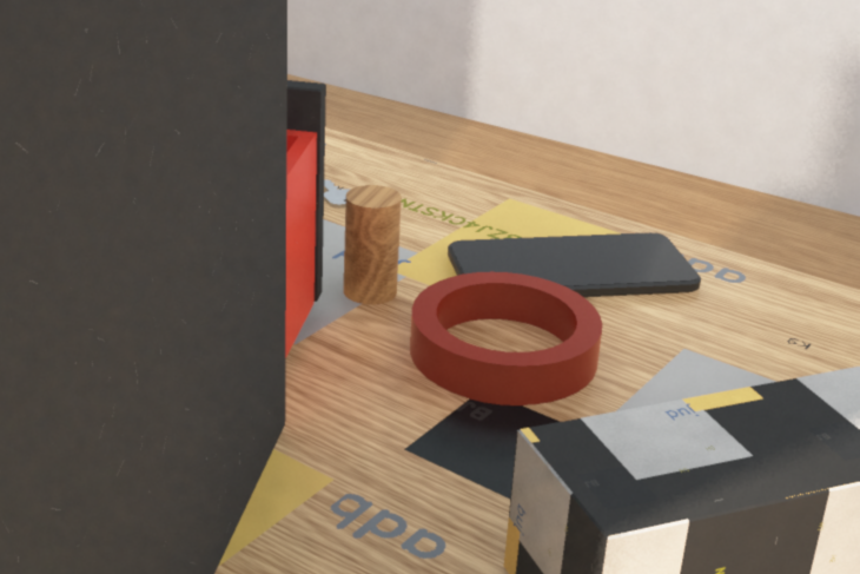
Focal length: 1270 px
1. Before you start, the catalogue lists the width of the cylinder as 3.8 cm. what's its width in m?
The cylinder has a width of 0.038 m.
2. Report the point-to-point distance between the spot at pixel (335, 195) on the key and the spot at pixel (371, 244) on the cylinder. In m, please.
Taking depth into account, the spot at pixel (335, 195) on the key and the spot at pixel (371, 244) on the cylinder are 0.188 m apart.
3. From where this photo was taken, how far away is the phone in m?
The phone has a depth from the camera of 0.948 m.
